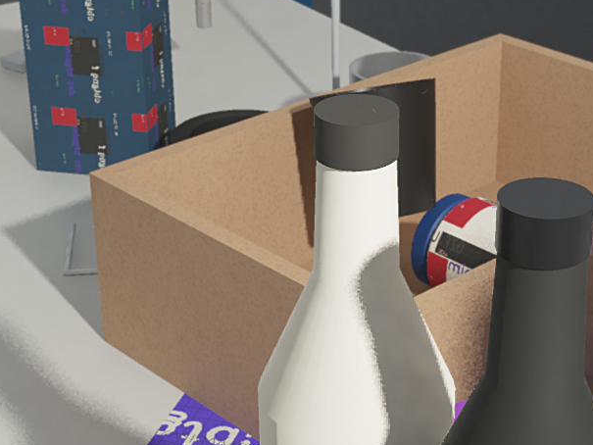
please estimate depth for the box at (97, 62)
45.5 in.

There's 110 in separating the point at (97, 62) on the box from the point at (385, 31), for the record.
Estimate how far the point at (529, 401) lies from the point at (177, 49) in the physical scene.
43.6 in.

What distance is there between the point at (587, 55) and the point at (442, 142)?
106.2 in.

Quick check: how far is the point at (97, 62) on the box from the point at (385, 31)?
110 in.

